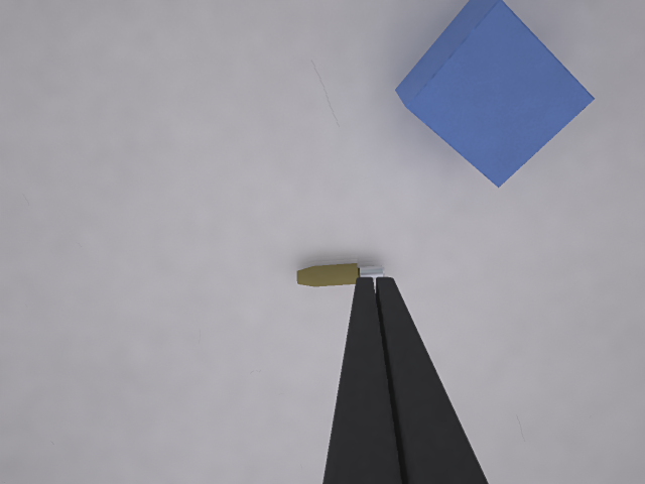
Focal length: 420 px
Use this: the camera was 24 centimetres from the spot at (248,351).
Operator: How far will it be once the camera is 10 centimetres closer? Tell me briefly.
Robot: It works out to 14 centimetres.
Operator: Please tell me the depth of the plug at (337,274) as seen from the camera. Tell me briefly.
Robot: Measured from the camera, the plug at (337,274) is 20 centimetres away.
